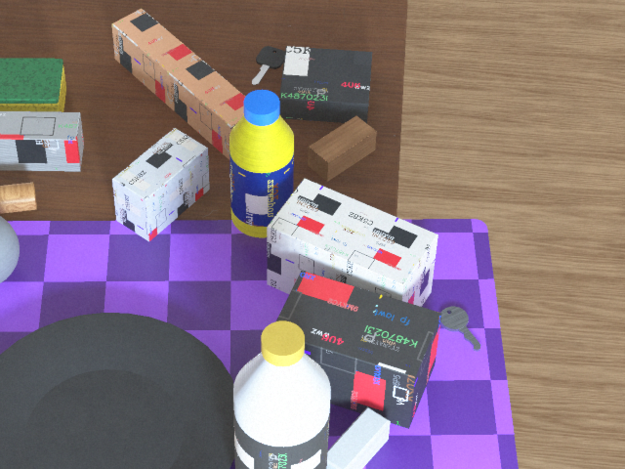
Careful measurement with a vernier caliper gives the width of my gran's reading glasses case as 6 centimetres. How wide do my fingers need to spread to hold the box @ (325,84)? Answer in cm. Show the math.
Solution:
Distance ≈ 152.1 cm
Edge pixels: (281, 82), (369, 88)
Size in pixels = √((369 - 281)² + (88 - 82)²) = 88 px
Focal length ≈ 1610 px
Physical size = distance × size in pixels / focal length = 152.1 × 88 / 1610 = 8.3 cm
